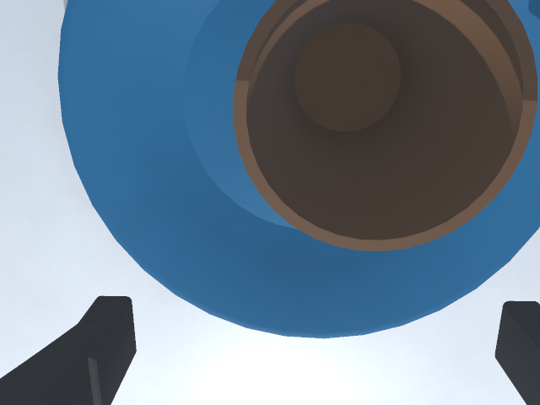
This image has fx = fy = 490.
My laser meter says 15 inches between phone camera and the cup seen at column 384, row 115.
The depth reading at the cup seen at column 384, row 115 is 15 inches.
